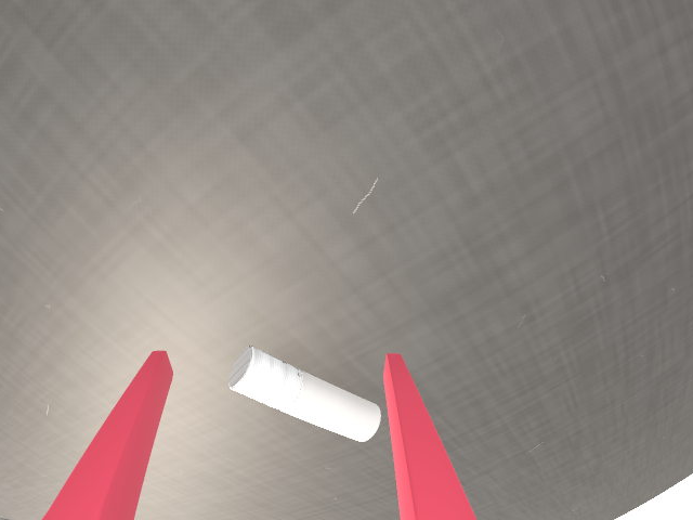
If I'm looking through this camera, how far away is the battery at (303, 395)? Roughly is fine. 12 centimetres
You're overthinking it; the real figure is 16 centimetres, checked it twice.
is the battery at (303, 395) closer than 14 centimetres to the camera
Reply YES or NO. NO
